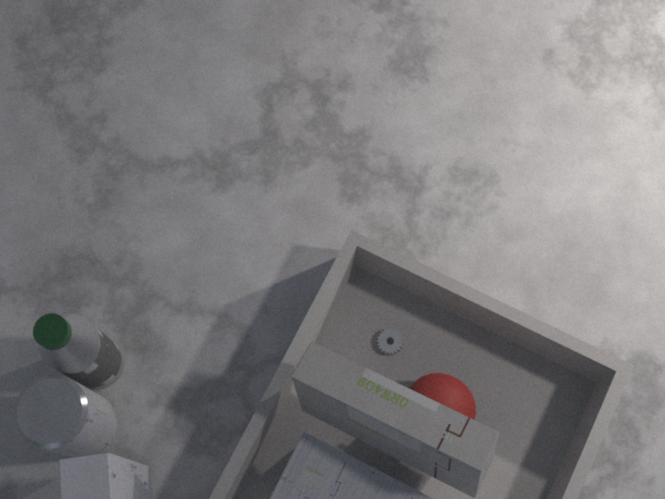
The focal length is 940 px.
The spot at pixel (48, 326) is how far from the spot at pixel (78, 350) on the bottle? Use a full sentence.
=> The vector from the spot at pixel (78, 350) on the bottle to the spot at pixel (48, 326) has a length of 0.041 m.
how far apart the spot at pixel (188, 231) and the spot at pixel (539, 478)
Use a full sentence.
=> As the crow flies, the spot at pixel (188, 231) to the spot at pixel (539, 478) is 0.446 m.
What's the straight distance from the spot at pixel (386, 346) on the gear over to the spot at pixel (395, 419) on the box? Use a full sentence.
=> The direct distance between the spot at pixel (386, 346) on the gear and the spot at pixel (395, 419) on the box works out to 0.174 m.
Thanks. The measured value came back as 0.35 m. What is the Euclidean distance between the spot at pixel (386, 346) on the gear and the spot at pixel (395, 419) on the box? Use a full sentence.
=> The straight-line distance between the spot at pixel (386, 346) on the gear and the spot at pixel (395, 419) on the box is 0.35 m.
